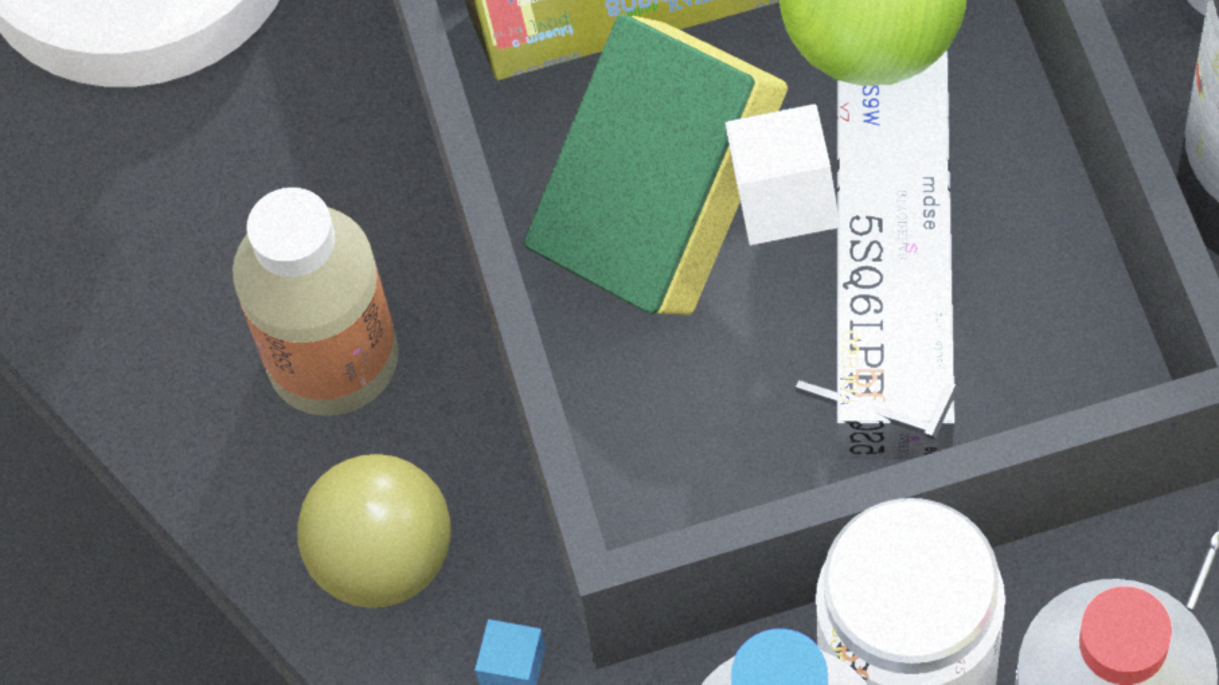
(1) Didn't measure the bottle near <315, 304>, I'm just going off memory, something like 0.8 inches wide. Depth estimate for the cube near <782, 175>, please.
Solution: 47.1 inches
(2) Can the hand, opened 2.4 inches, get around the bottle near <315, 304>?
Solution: Yes
